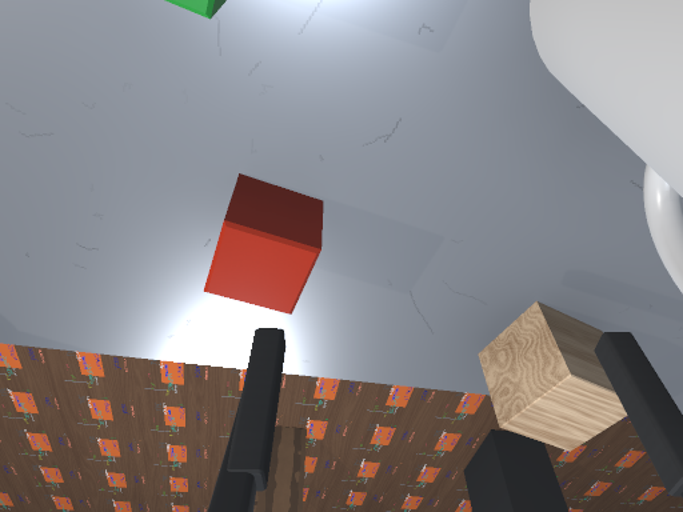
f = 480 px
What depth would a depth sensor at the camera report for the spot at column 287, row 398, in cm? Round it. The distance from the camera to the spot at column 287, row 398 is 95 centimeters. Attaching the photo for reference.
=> 95 centimeters
